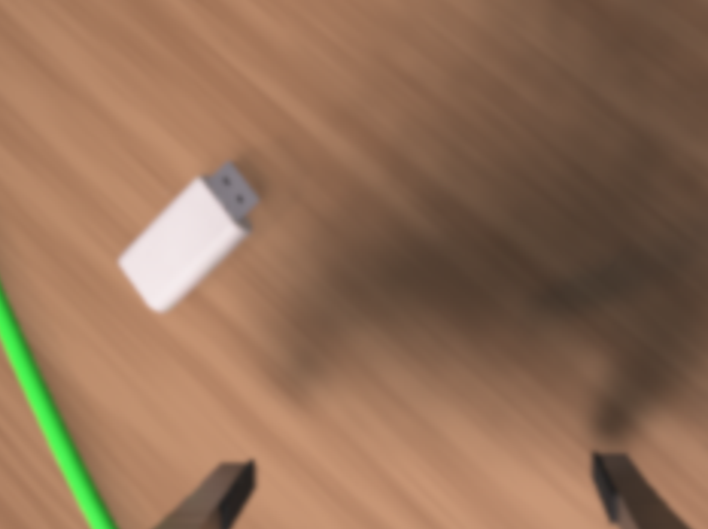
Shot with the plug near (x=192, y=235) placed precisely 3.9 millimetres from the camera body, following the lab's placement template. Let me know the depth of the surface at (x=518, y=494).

Roughly 170 millimetres.

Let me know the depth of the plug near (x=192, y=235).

It looks closer to 192 millimetres, so I'd double-check that 3.9 millimetres.

